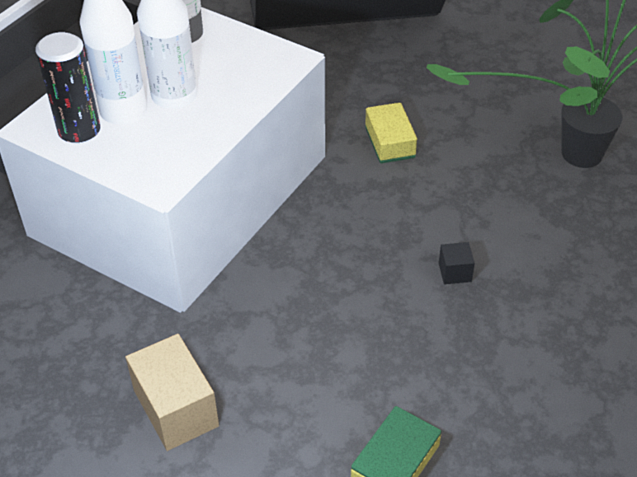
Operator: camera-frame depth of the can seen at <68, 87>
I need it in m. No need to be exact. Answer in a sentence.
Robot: The depth is 1.2 metres.
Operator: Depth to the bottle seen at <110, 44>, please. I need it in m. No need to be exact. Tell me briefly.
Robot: Roughly 1.2 metres.
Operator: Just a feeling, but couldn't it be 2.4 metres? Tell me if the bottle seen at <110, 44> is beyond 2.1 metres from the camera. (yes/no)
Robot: no
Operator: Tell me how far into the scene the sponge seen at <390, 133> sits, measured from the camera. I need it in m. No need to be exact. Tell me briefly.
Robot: 1.5 metres or so.
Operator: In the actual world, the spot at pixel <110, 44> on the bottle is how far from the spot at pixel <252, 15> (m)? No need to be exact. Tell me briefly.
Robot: About 0.6 metres apart.
